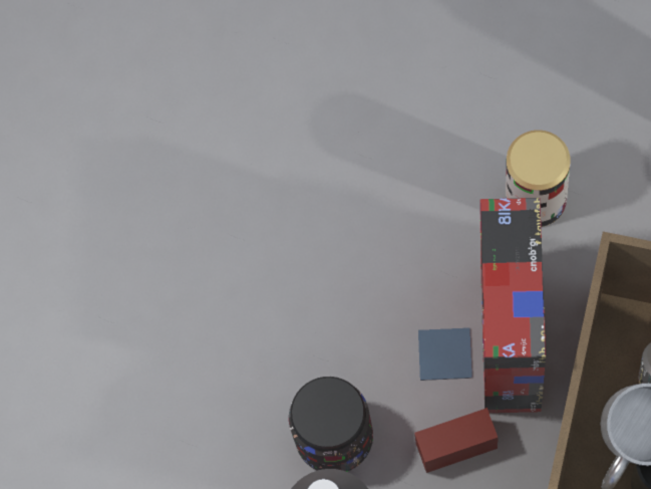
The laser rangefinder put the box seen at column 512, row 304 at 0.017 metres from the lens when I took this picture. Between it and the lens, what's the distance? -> Roughly 2.17 metres. The 0.017 metres figure must have the wrong number or unit.
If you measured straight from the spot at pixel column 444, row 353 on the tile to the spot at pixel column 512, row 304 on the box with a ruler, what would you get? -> 0.22 metres
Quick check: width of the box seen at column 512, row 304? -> 0.06 metres
